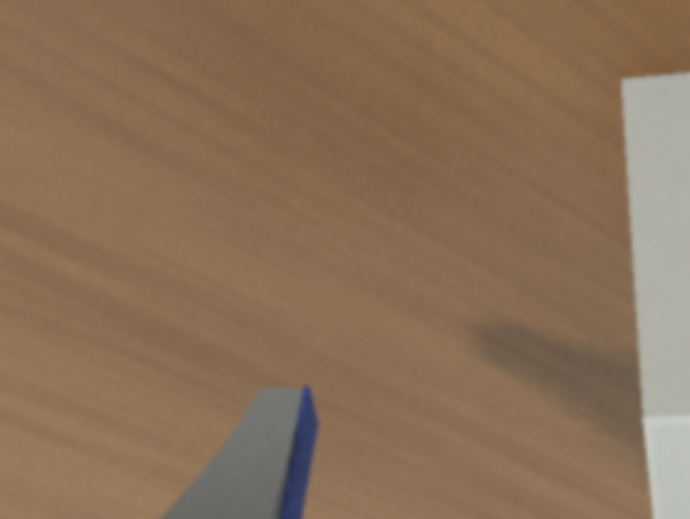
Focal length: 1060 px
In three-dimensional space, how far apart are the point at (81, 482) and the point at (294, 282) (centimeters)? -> 7.4 cm
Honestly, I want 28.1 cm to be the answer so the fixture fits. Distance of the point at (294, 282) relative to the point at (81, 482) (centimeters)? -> 7.4 cm
